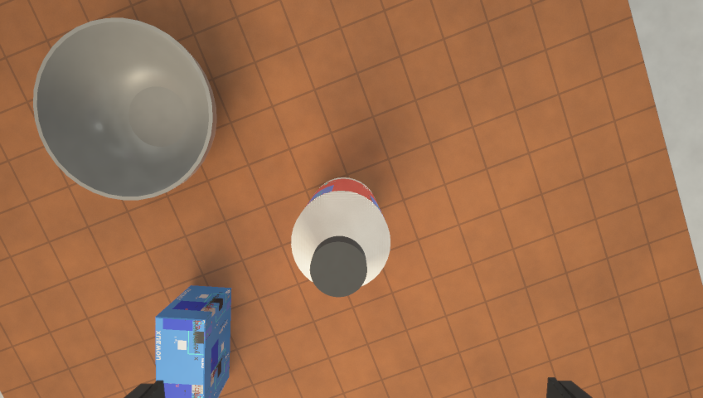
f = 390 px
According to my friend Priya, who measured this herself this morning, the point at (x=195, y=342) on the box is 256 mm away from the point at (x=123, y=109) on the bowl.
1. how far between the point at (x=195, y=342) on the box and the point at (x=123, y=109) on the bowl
256 mm
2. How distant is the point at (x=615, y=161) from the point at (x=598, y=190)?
36 mm
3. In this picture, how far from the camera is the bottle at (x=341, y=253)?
231 mm
